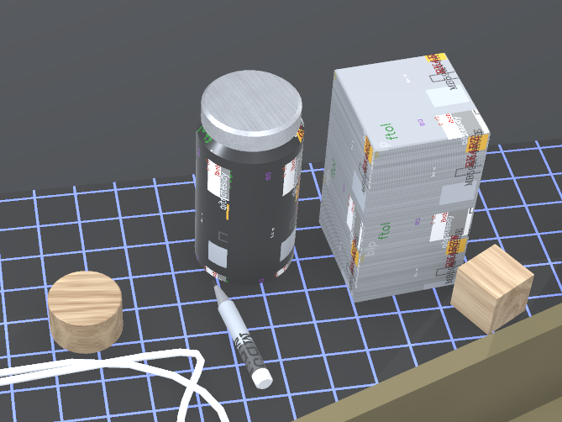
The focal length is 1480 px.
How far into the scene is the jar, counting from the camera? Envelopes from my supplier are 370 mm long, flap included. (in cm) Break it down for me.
Physical size ~ 13.1 cm
Edges: (244, 284), (252, 70)
Size in pixels = sqrt((252 - 244)**2 + (284 - 70)**2) = 214 px
Distance from the camera = focal length * physical size / size in pixels = 1480 * 13.1 / 214 = 90.6 cm
